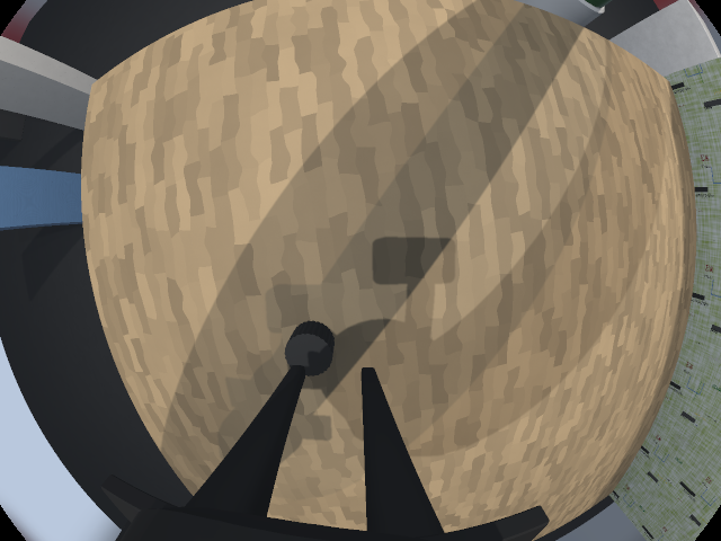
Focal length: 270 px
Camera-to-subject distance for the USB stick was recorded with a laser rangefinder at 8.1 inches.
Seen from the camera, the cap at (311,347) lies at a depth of 5.5 inches.
